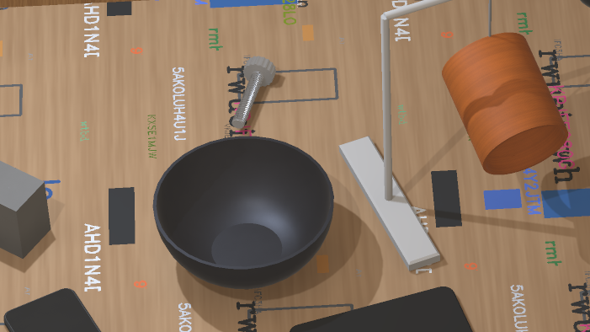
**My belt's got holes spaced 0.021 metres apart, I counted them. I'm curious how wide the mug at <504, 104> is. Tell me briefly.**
Probably around 0.08 metres.

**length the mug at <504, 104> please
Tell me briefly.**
Approximately 0.13 metres.

